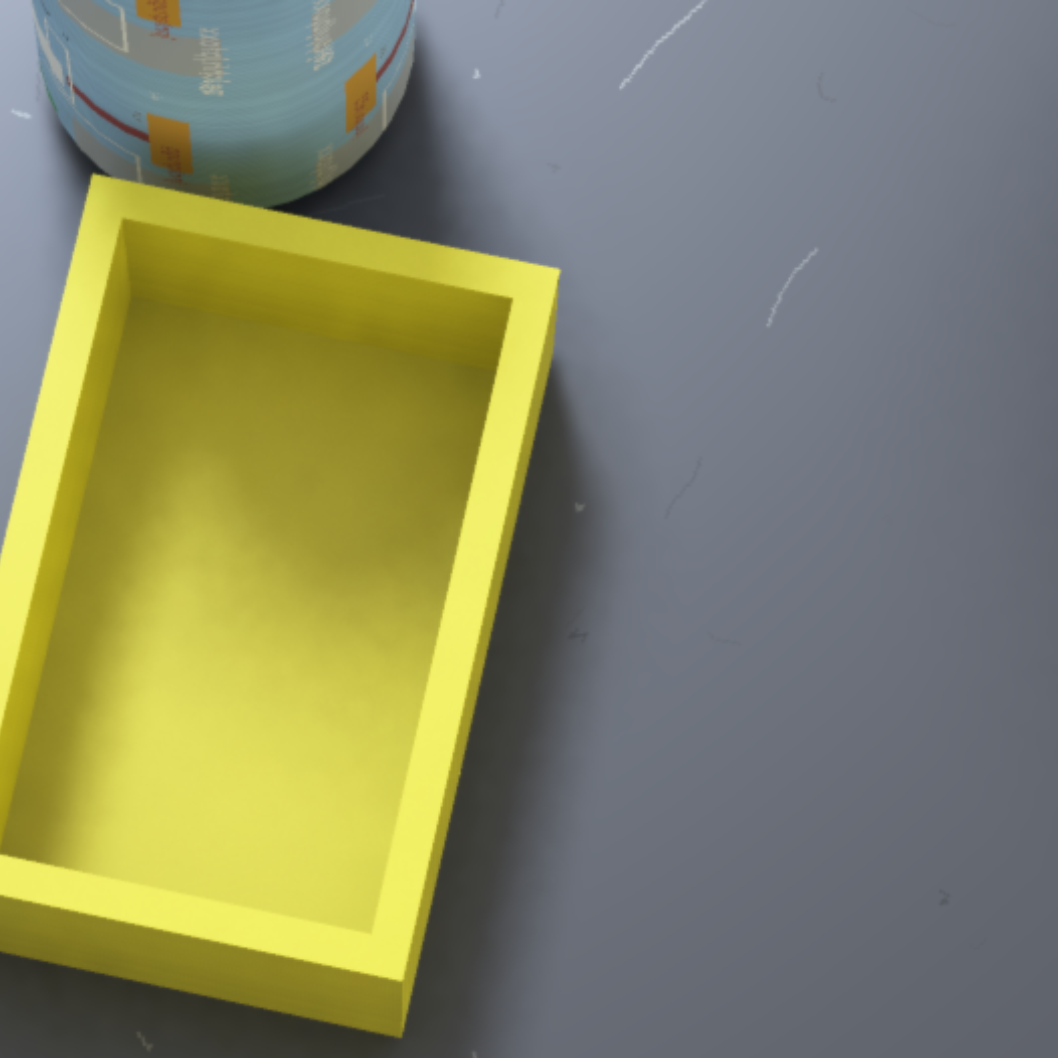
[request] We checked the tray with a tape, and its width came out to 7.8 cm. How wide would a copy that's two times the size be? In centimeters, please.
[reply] 15.6 cm
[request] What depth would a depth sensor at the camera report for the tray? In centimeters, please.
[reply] 112.1 cm
